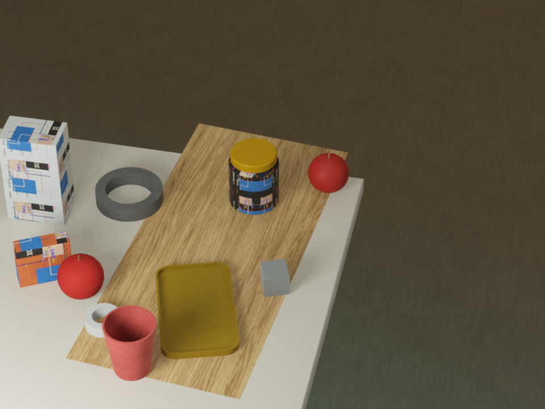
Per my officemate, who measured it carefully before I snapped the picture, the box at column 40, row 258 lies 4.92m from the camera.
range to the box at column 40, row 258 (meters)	4.92
